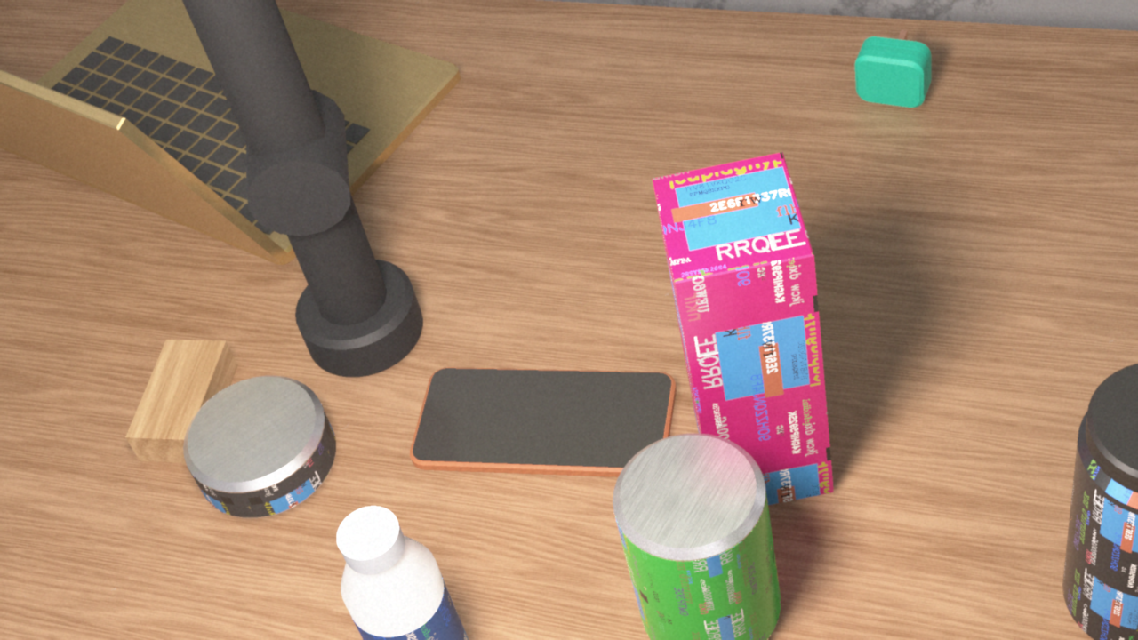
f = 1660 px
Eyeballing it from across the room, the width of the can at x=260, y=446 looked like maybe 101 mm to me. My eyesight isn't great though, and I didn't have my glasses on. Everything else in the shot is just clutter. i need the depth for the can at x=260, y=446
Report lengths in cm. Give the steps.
Real span ≈ 8.3 cm
Endpoints: (194, 477), (326, 417)
Span in the image = √((326 − 194)² + (477 − 417)²) = 145 px
Distance = focal length × real span ÷ span in the image = 1660 × 8.3 ÷ 145 = 95.0 cm
